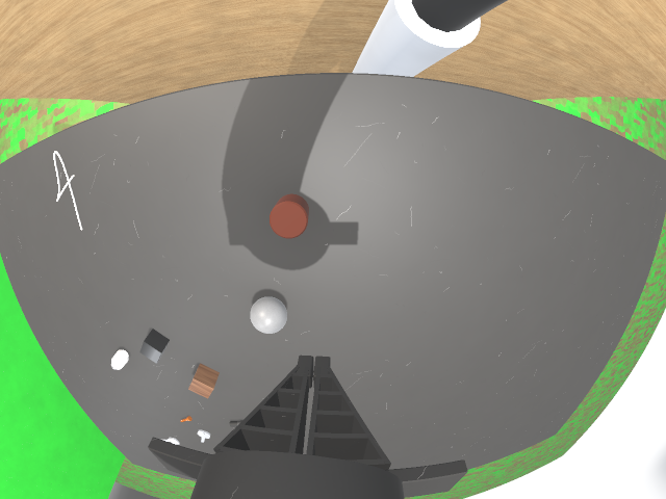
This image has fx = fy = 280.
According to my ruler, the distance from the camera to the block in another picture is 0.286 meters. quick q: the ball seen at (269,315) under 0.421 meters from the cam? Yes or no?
yes
